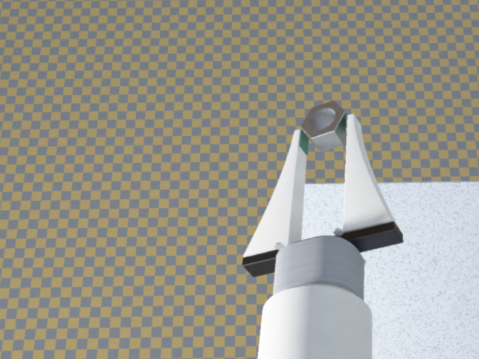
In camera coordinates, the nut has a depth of 21 inches.
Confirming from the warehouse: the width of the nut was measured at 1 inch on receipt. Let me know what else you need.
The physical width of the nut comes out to 1 inch.
